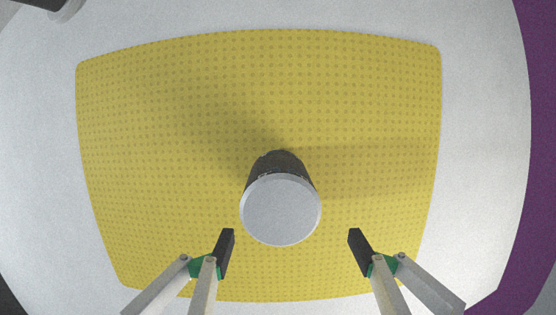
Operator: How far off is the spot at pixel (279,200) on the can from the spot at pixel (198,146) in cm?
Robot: 15
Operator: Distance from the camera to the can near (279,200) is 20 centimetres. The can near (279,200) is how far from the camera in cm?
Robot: 20
